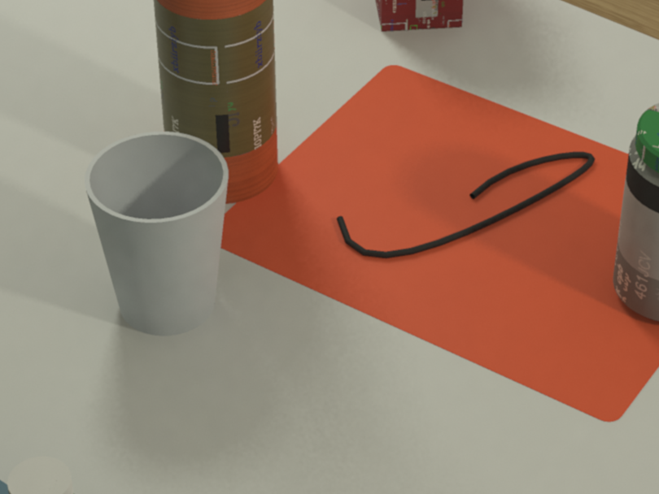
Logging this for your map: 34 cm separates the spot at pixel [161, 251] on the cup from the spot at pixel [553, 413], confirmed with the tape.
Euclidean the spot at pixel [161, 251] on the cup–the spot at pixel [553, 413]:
34 cm.
